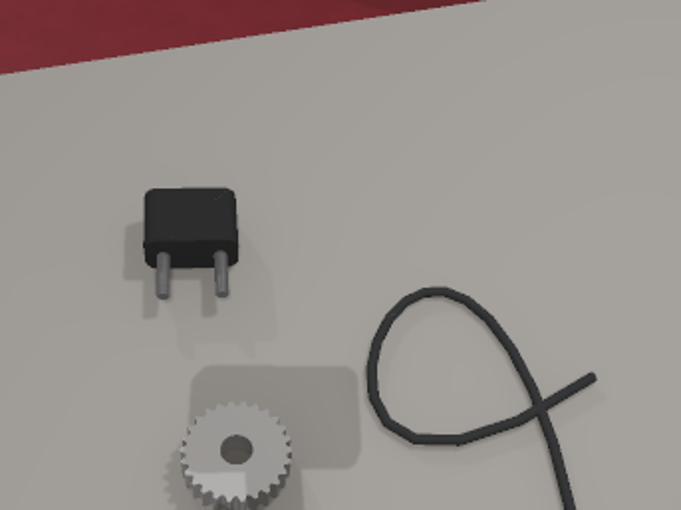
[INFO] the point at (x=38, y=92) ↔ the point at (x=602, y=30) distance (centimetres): 26
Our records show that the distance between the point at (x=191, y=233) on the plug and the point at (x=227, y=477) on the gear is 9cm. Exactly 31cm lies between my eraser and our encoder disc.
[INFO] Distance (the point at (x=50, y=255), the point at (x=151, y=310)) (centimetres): 4
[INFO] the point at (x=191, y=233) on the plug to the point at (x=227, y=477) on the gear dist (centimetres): 9
